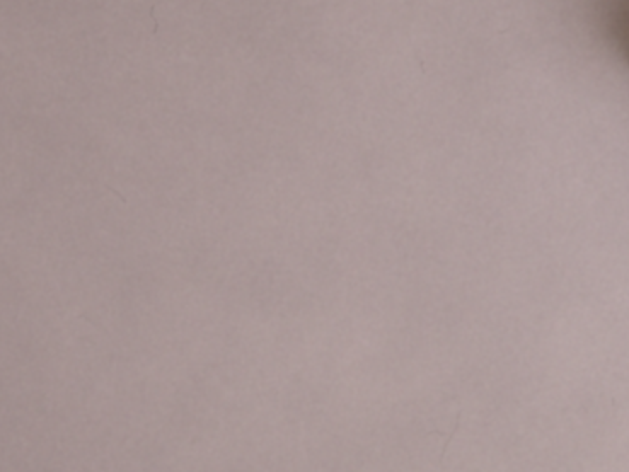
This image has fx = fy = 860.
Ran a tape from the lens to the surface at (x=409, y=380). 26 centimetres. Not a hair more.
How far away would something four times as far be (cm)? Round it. 104 centimetres.
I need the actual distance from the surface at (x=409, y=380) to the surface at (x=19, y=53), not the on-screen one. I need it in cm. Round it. 14 centimetres.
